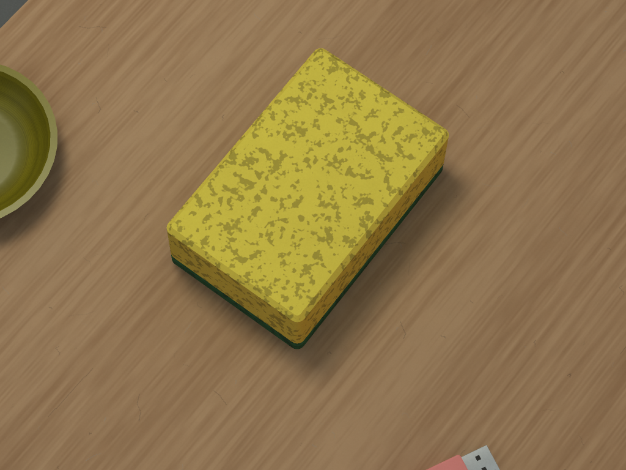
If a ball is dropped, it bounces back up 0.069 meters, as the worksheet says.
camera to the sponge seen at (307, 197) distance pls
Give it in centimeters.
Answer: 71
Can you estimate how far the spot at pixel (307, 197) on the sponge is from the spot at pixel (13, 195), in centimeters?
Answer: 12.6
